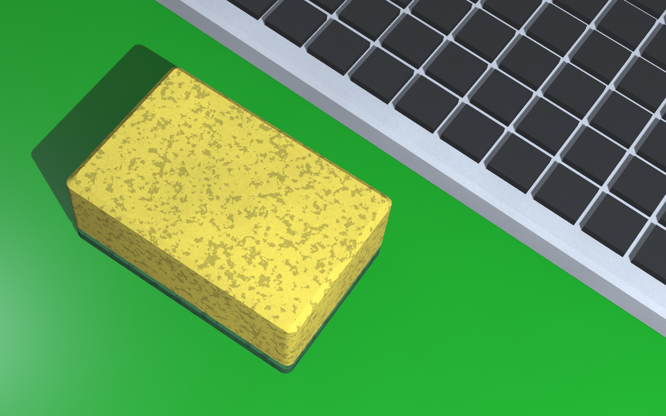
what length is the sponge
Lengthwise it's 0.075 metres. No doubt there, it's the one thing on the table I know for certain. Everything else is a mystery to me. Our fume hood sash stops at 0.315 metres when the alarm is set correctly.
0.075 metres.
